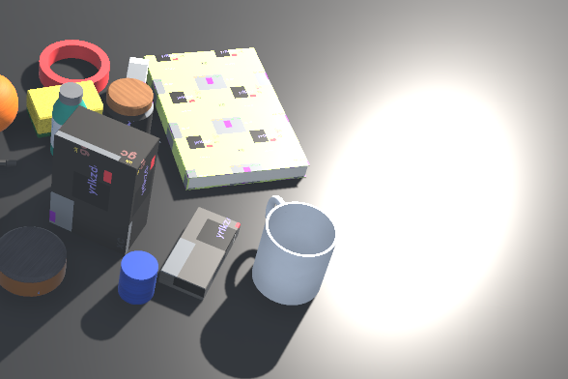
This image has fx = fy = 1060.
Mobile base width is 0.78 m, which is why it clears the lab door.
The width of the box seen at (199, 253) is 0.06 m.
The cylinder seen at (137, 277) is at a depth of 1.2 m.
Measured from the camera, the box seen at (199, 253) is 1.27 m away.
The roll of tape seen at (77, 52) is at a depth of 1.52 m.
